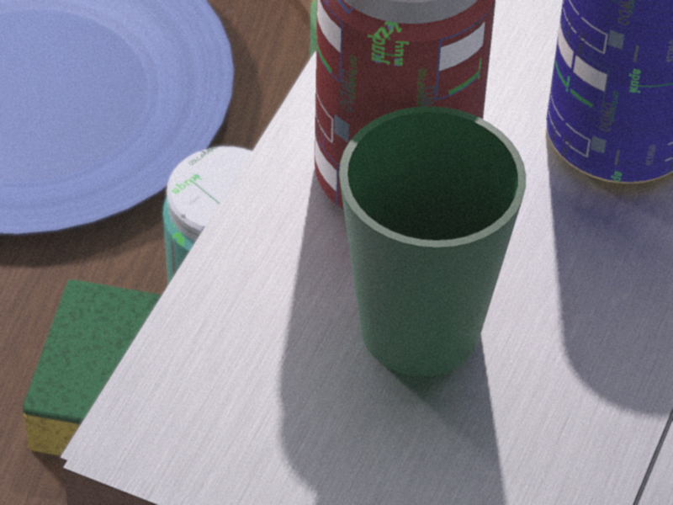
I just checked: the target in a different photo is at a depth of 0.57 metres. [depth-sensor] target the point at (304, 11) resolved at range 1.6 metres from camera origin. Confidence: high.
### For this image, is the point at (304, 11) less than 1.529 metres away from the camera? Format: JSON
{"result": false}

